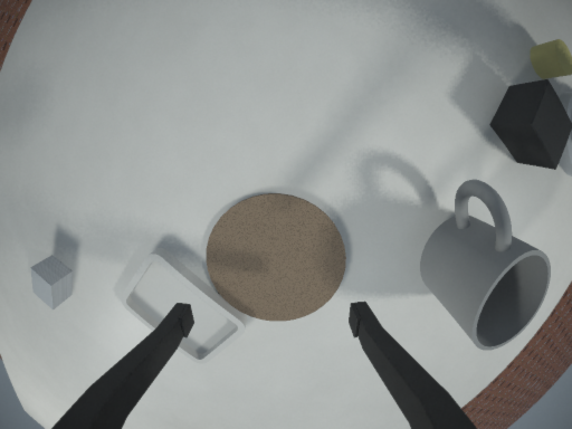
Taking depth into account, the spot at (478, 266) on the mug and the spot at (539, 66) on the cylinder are 0.197 metres apart.
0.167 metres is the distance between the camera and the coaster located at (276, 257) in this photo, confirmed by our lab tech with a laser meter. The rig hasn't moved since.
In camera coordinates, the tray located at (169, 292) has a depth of 0.178 metres.
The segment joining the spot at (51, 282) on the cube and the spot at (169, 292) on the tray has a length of 0.115 metres.
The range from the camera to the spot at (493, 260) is 0.104 metres.
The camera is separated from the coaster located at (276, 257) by 0.167 metres.
